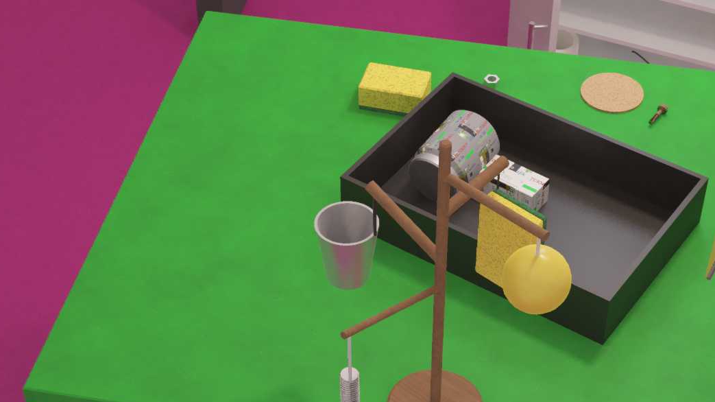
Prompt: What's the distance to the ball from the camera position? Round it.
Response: roughly 1.4 metres

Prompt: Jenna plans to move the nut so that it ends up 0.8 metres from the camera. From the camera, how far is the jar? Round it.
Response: roughly 1.9 metres

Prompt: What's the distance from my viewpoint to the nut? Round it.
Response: roughly 2.1 metres

